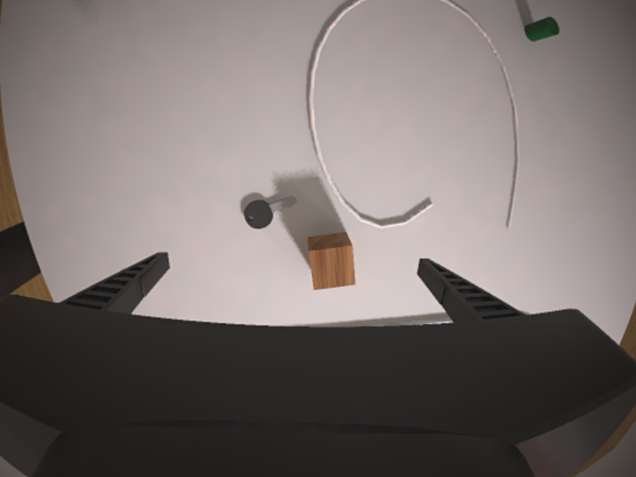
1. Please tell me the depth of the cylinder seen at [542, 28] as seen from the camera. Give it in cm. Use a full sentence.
The depth of the cylinder seen at [542, 28] is 15.6 centimetres.
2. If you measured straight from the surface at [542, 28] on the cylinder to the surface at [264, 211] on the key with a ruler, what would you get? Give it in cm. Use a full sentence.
The surface at [542, 28] on the cylinder and the surface at [264, 211] on the key are 27.5 centimetres apart.
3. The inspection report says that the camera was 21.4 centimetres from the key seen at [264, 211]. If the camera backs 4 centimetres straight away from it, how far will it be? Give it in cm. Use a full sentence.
Going by the figure you gave, it's 25.4 centimetres.
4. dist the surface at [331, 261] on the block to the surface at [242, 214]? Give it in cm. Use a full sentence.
The straight-line distance between the surface at [331, 261] on the block and the surface at [242, 214] is 7.5 centimetres.
